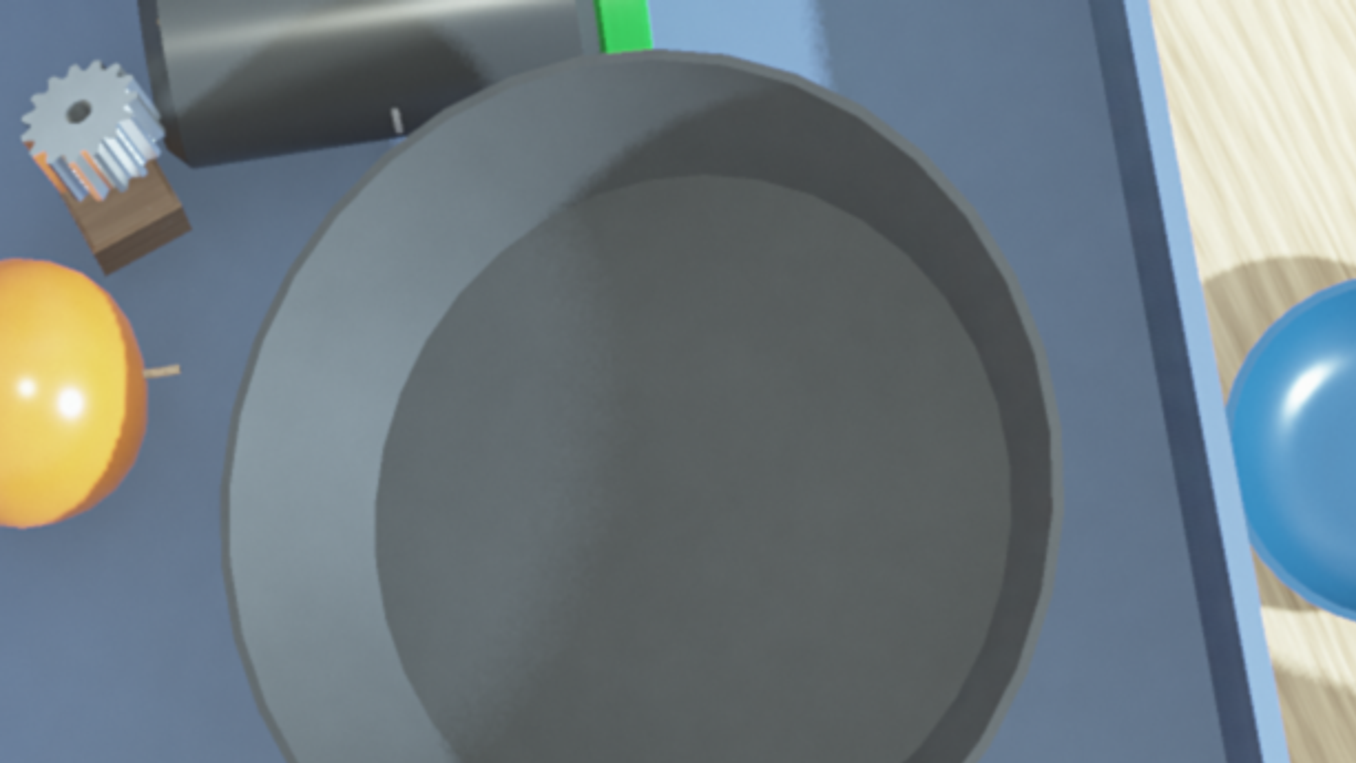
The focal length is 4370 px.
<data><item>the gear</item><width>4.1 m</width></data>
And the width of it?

That 4.1 m doesn't fit this picture. I'd estimate 0.034 m.

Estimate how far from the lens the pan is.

Roughly 1.191 m.

